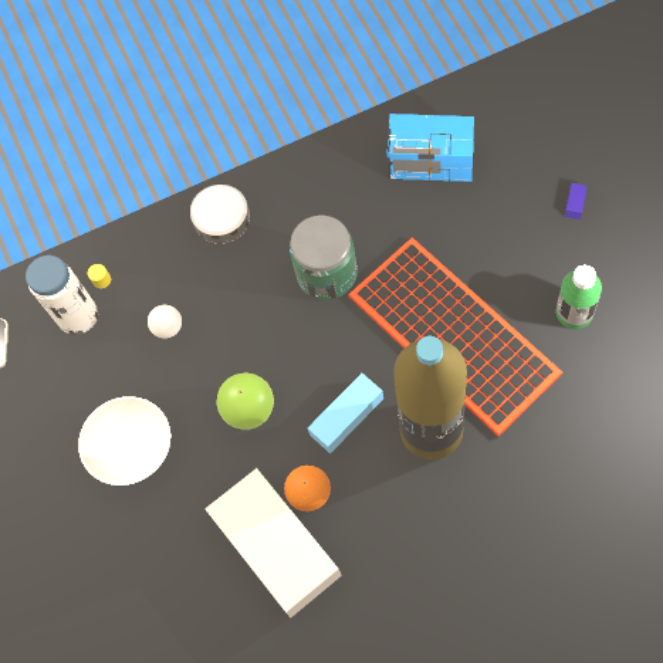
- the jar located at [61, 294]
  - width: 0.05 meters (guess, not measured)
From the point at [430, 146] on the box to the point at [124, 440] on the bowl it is 0.61 meters.
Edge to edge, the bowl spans 0.12 meters.
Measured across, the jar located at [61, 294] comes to 0.06 meters.
